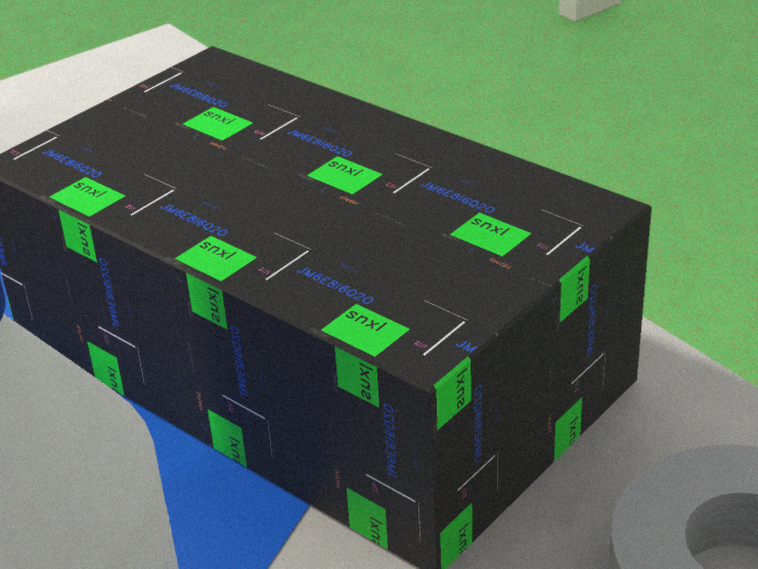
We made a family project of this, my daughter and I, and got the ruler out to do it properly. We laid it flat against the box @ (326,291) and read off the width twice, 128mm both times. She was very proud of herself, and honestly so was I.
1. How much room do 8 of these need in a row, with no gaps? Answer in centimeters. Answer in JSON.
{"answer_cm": 102.4}
